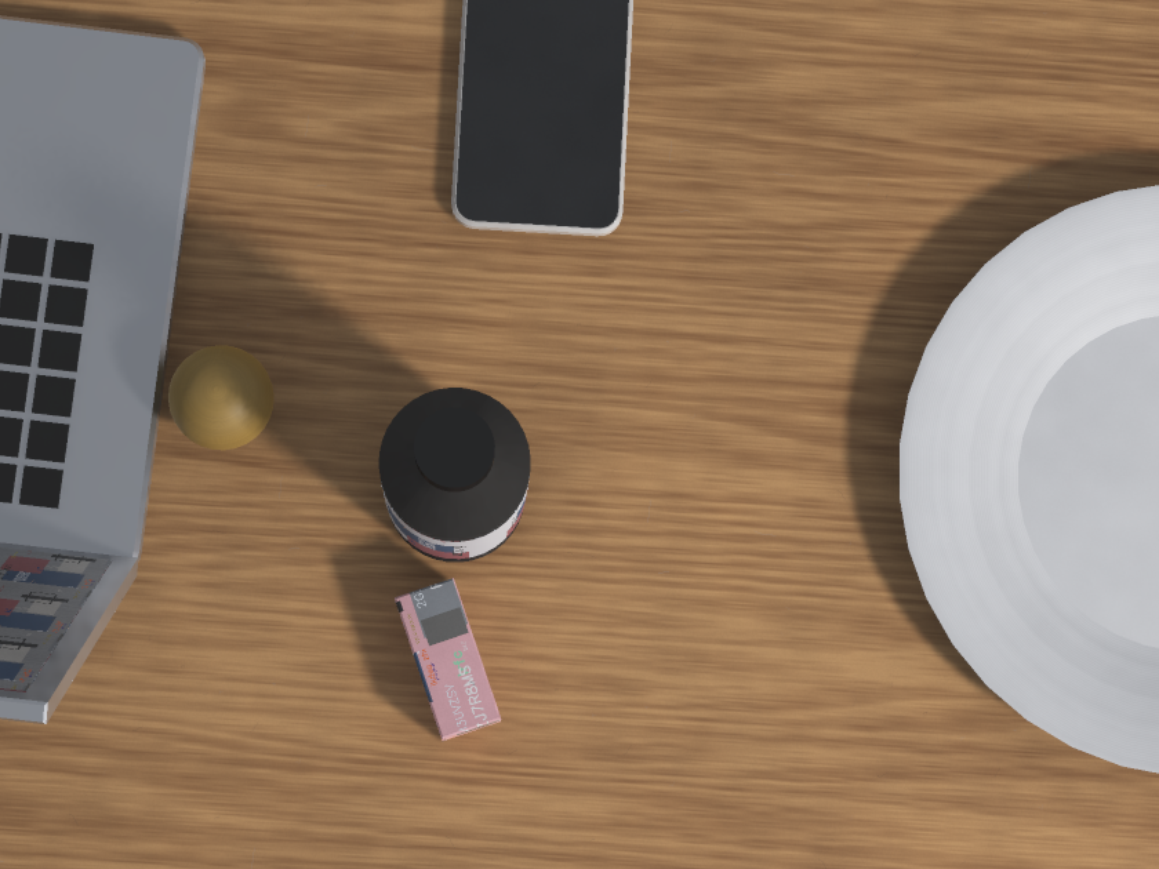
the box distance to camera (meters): 1.155
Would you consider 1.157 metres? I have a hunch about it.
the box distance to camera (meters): 1.155
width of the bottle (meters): 0.057
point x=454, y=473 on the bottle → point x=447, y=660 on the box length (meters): 0.127
